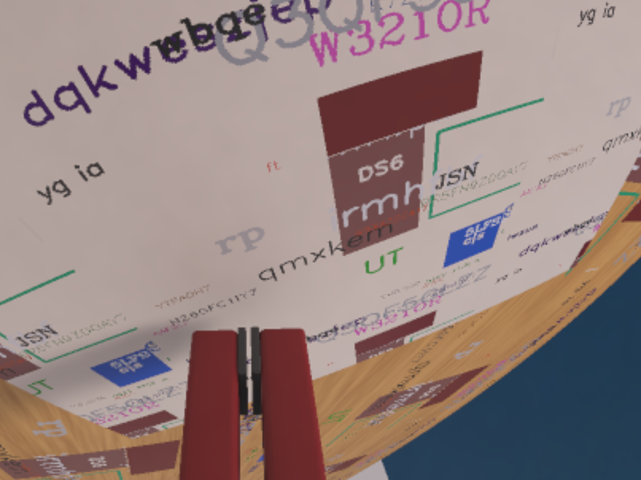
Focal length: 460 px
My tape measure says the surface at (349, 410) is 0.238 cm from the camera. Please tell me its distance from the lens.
I think there's been a mix-up: it looks like 0.238 m, not 0.238 cm.
